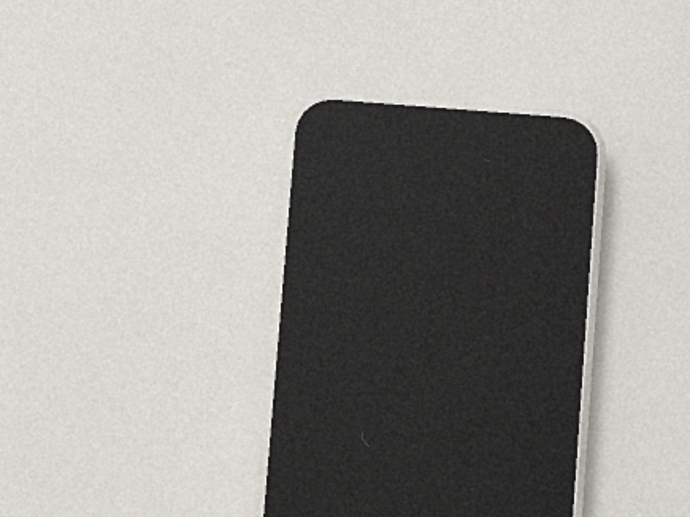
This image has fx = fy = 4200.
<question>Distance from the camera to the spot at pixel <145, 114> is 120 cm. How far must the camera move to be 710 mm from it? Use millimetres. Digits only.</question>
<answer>490</answer>
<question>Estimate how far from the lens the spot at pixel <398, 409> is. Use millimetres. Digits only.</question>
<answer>1172</answer>
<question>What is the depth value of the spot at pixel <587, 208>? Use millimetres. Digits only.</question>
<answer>1184</answer>
